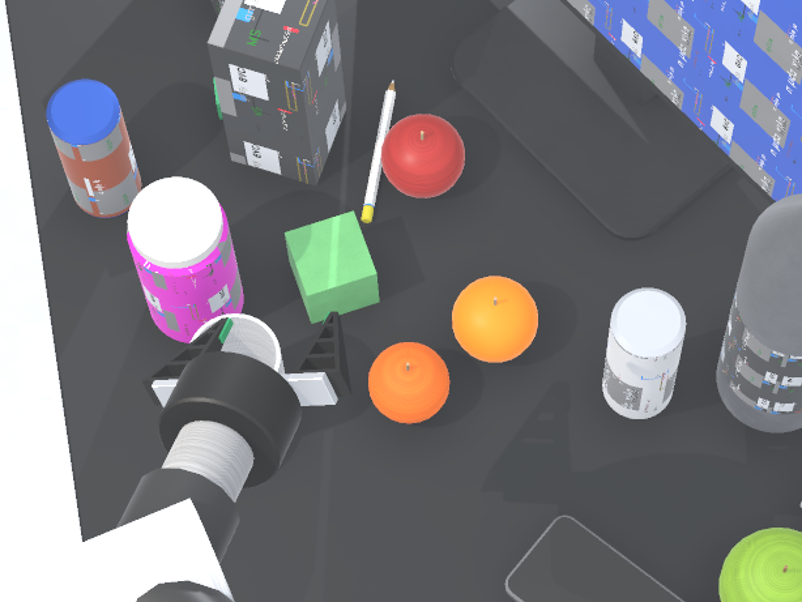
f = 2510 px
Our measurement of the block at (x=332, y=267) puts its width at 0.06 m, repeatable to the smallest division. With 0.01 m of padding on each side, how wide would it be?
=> 0.08 m
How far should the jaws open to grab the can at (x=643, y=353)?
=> 0.05 m
